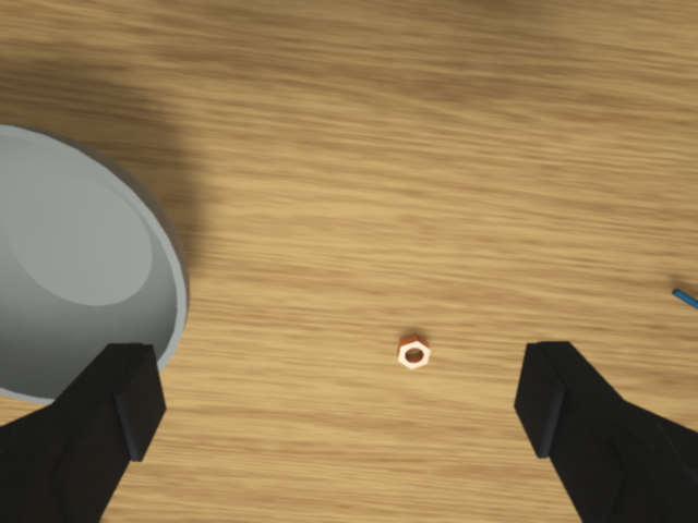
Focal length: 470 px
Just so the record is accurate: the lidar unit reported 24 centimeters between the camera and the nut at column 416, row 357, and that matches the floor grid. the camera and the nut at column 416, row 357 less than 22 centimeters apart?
No
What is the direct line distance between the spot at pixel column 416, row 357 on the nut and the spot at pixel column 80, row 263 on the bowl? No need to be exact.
Straight line: 17 centimeters.
